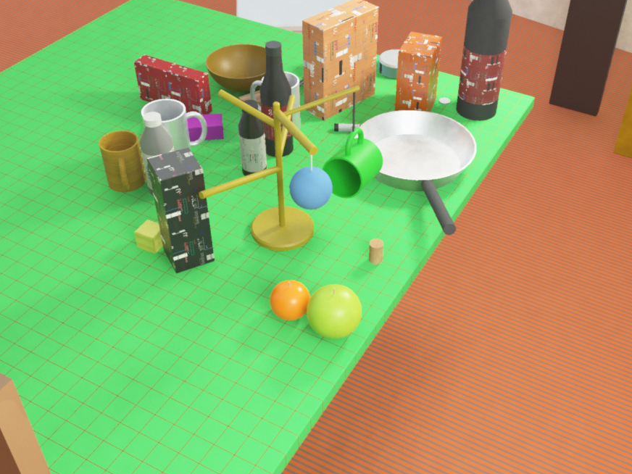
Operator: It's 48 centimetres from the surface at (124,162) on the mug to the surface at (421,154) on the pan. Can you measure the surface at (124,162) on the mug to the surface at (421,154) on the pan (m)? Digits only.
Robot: 0.48
